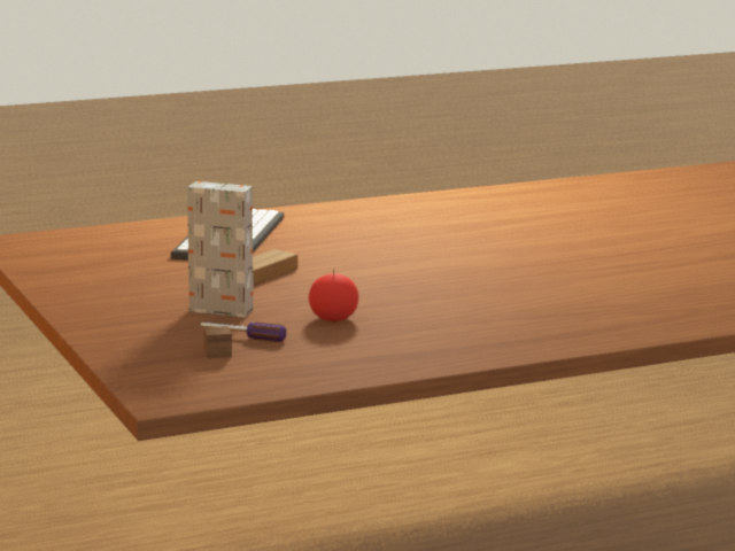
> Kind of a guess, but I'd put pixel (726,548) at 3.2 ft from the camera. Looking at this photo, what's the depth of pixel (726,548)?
approx. 12.1 ft
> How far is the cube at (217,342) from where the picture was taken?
approx. 9.2 ft
